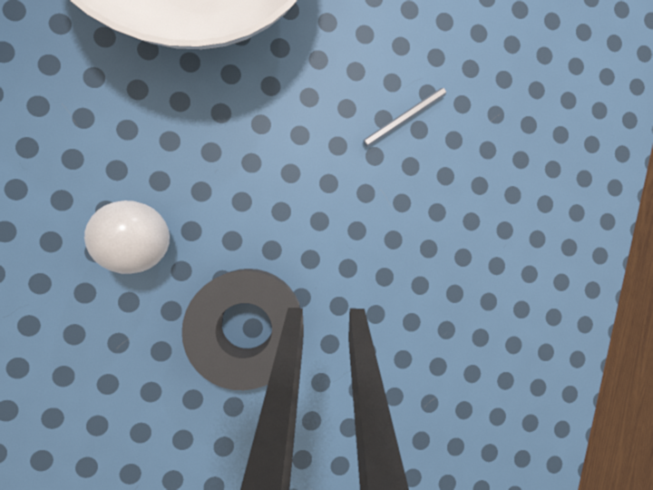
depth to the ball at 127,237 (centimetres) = 16
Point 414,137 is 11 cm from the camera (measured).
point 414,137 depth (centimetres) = 11
